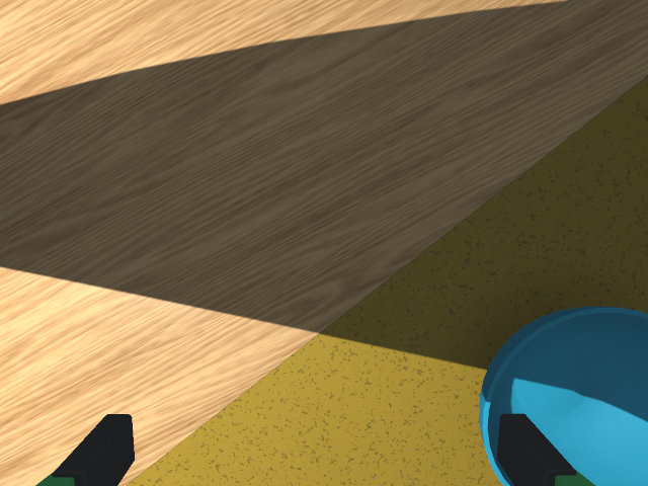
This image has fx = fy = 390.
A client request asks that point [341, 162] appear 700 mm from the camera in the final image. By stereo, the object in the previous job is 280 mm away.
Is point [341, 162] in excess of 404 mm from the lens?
no
